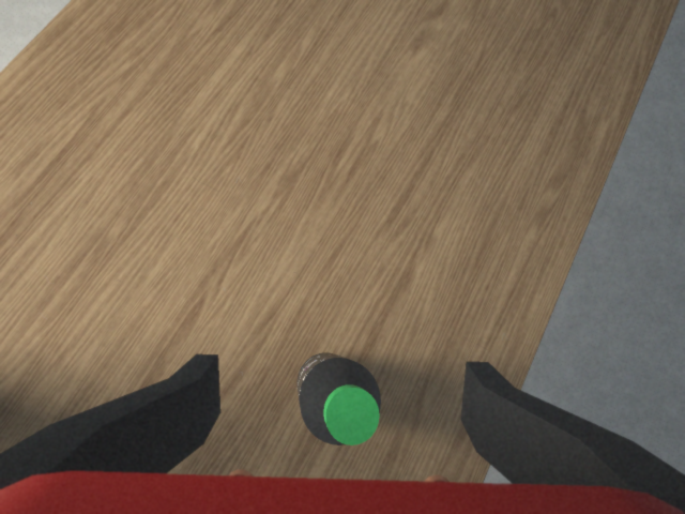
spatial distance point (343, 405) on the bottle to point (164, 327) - 231 mm
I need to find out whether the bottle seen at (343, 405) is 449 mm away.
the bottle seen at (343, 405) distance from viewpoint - 211 mm
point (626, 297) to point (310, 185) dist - 1237 mm
